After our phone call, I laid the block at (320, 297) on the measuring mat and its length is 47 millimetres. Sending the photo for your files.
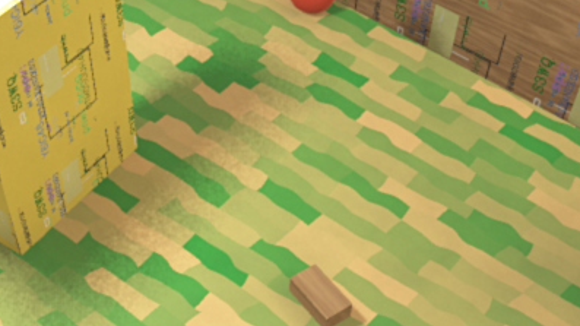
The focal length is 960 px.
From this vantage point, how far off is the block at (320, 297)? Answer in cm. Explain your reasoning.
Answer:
Real span = 4.7 cm (as stated)
Edges: (300, 274), (341, 320)
Span in the image = √((341 - 300)² + (320 - 274)²) = 62 px
Distance from the camera = focal length × real span / span in the image = 960 × 4.7 / 62 = 72.8 cm
